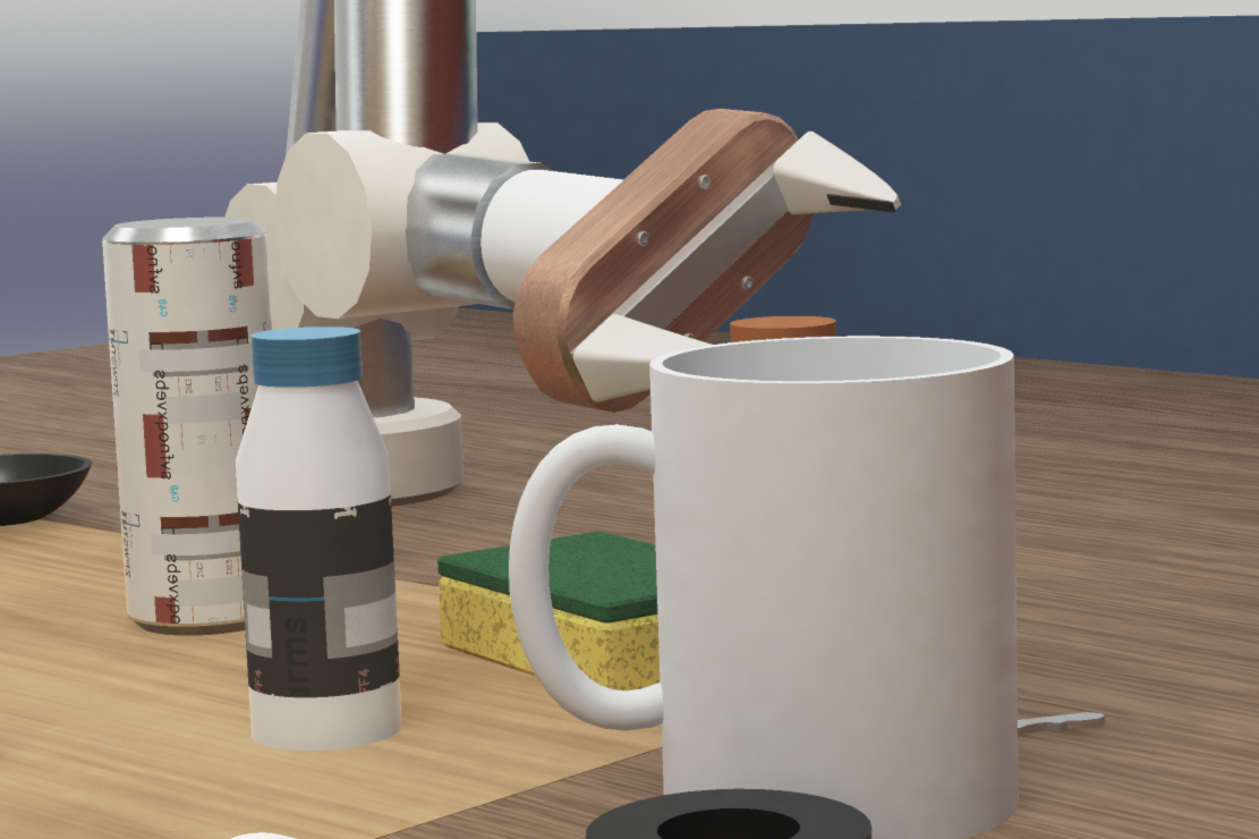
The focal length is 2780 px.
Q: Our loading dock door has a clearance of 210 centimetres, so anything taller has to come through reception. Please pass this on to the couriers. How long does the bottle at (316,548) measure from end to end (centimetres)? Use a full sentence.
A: The true length of the bottle at (316,548), not its pixel size, is 11.6 centimetres.
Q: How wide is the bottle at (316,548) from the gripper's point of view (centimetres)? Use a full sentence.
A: Width-wise, the bottle at (316,548) comes in at 4.2 centimetres.
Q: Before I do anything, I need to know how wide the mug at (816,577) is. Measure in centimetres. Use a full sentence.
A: The physical width of the mug at (816,577) comes out to 12.4 centimetres.
